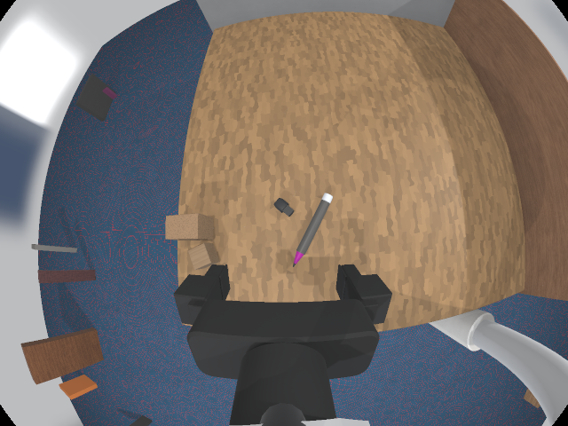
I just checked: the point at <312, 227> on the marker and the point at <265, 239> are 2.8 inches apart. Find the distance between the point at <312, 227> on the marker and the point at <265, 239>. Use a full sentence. The direct distance between the point at <312, 227> on the marker and the point at <265, 239> works out to 2.8 inches.
